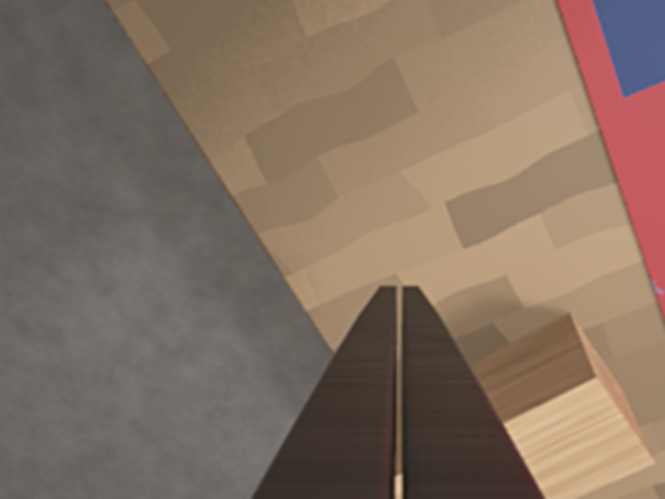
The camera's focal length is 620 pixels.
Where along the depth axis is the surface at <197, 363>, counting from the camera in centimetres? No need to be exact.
Roughly 128 cm.
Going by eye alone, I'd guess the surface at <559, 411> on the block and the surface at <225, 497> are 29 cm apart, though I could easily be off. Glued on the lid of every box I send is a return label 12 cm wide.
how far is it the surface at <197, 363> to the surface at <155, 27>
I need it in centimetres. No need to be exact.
Around 113 cm, point to point.
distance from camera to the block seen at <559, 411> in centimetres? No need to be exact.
It's about 22 cm away.
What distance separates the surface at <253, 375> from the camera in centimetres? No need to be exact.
Around 128 cm.
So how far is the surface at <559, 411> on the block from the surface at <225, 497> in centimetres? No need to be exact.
About 135 cm, straight-line.
